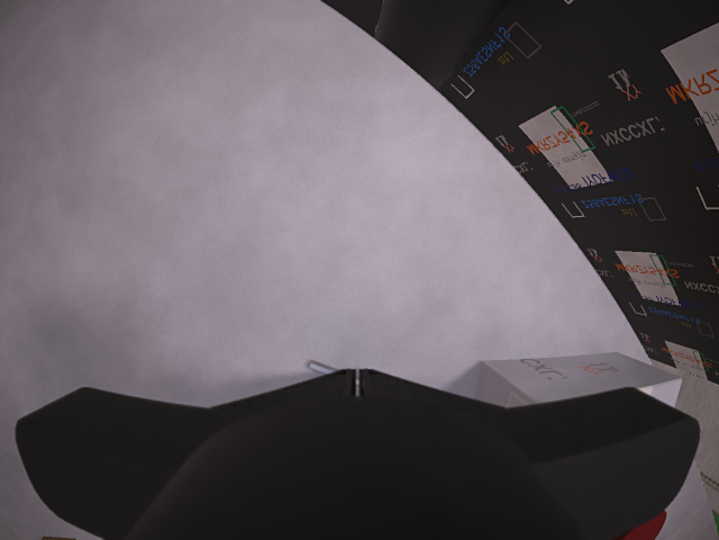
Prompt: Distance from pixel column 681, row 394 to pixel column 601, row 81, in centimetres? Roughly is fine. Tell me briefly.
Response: approx 138 centimeters

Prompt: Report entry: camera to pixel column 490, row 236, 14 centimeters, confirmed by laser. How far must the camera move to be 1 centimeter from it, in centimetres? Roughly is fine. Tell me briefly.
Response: That comes to 13 centimeters.

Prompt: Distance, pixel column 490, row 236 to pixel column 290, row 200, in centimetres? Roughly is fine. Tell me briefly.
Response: I get 8 centimeters.

